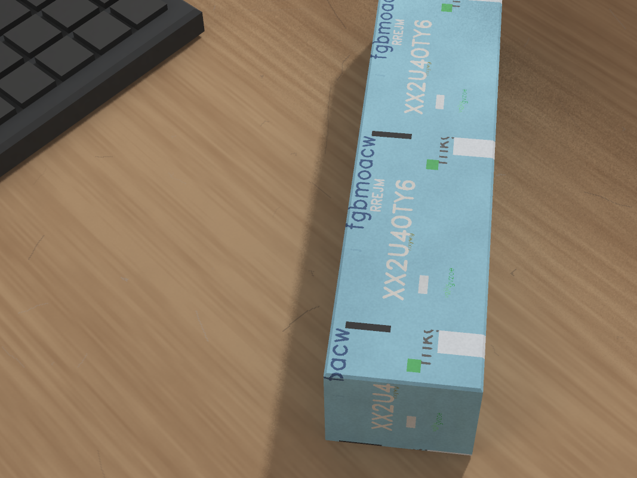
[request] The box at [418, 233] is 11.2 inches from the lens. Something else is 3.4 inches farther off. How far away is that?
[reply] 14.6 inches
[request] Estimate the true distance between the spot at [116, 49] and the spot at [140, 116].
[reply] 0.9 inches
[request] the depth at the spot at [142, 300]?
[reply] 12.2 inches
